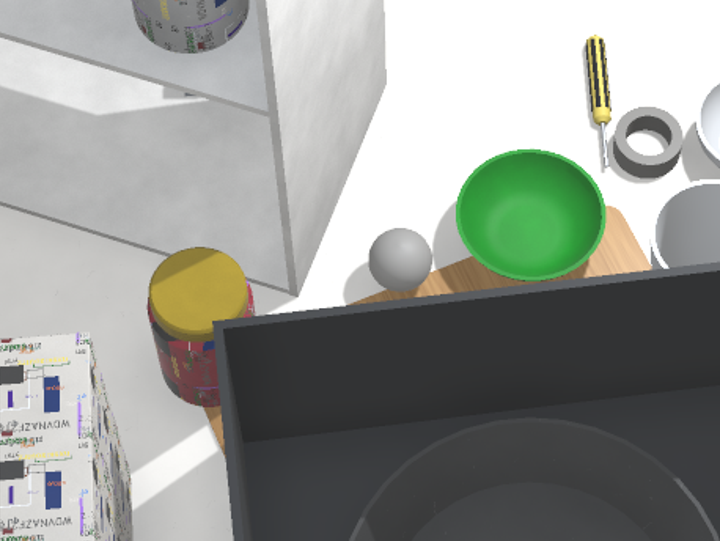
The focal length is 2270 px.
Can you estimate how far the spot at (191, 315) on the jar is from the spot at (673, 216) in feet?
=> approx. 1 ft
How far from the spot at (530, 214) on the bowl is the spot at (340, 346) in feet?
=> approx. 0.8 ft
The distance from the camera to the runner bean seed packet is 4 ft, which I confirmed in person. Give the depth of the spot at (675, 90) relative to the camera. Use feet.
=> approx. 5.2 ft
